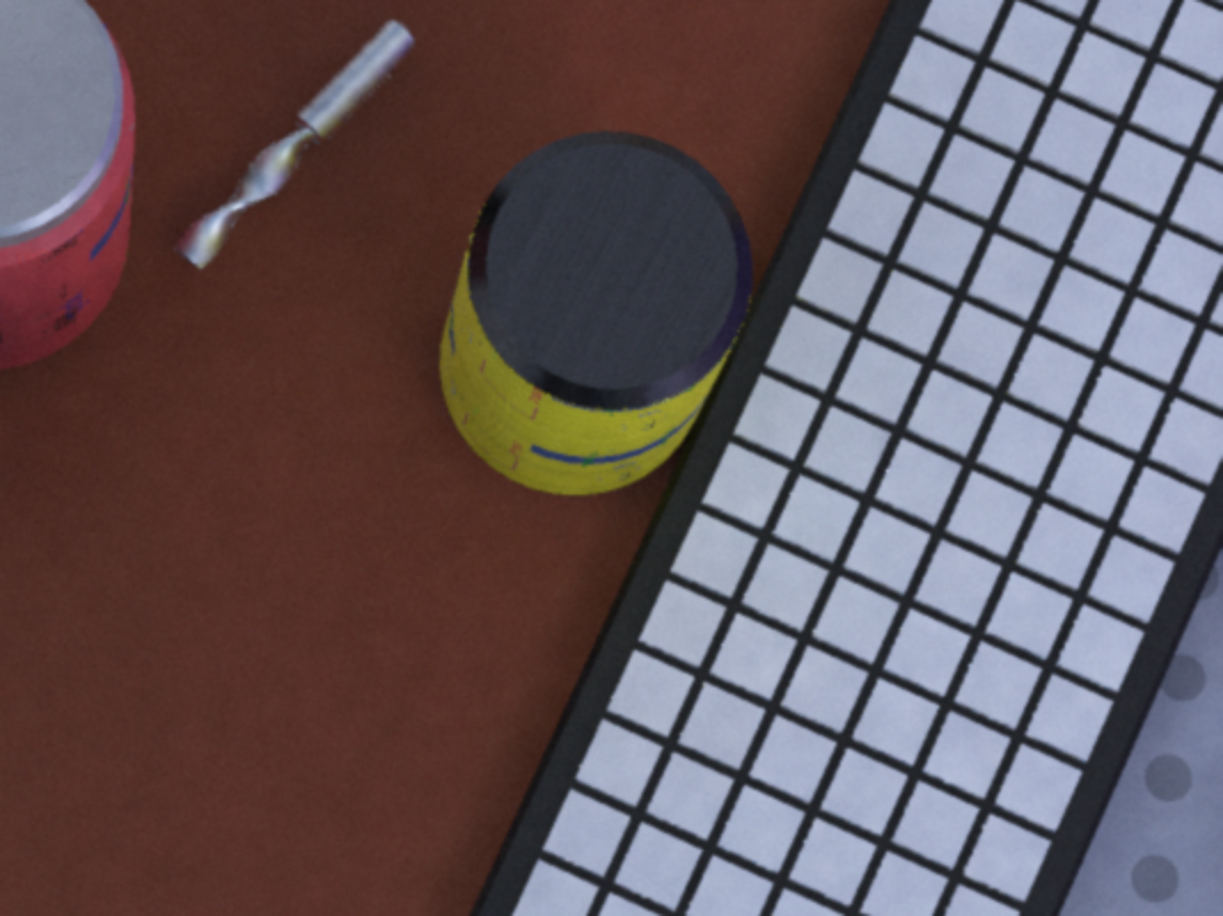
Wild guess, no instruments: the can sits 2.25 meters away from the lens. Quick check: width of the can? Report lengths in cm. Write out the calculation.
Depth: about 150.3 cm
Edge pixels: (468, 251), (716, 375)
Apparent size = sqrt((716 - 468)^2 + (375 - 251)^2) = 277 px
Focal length: about 6510 px
True size = depth * apparent size / focal length = 150.3 * 277 / 6510 = 6.4 cm
